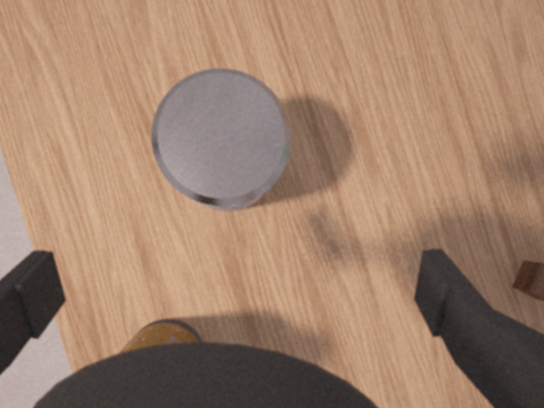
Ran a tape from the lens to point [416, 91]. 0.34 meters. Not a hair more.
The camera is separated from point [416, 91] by 0.34 meters.
